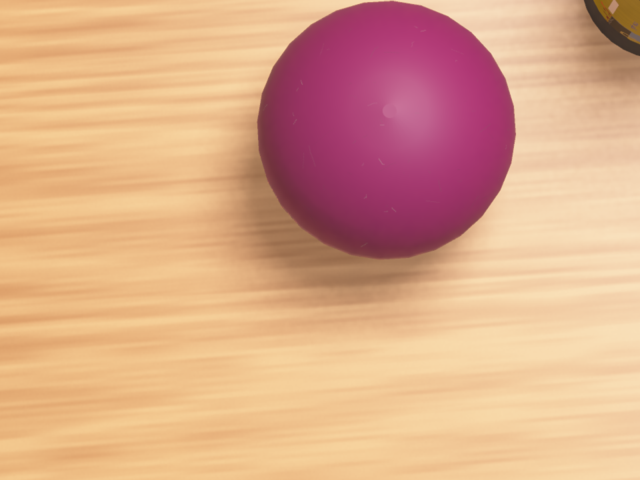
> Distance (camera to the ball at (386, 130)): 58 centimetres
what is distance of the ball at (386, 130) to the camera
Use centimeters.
58 centimetres
